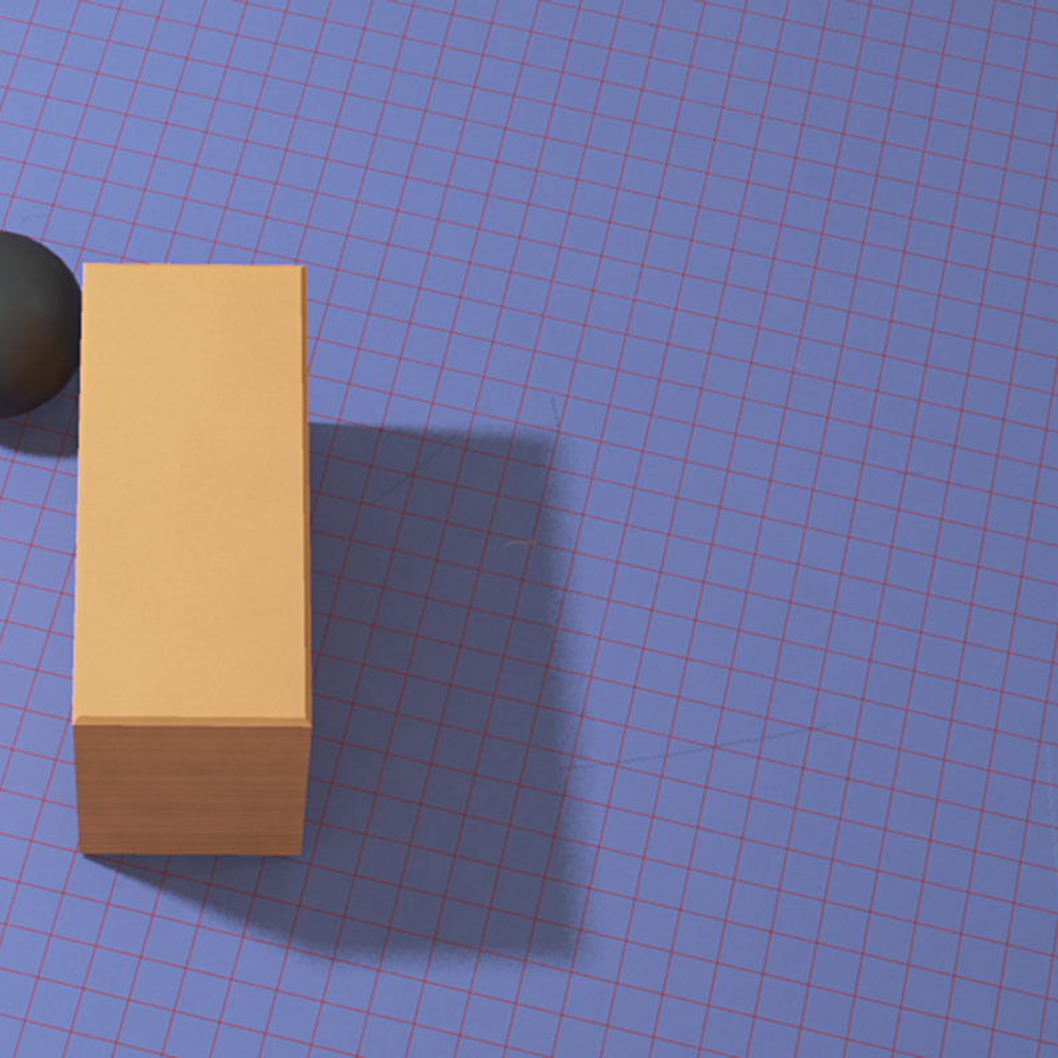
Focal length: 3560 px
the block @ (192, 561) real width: 49 millimeters
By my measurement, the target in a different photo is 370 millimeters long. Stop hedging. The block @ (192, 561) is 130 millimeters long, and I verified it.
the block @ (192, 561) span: 130 millimeters
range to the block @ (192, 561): 751 millimeters
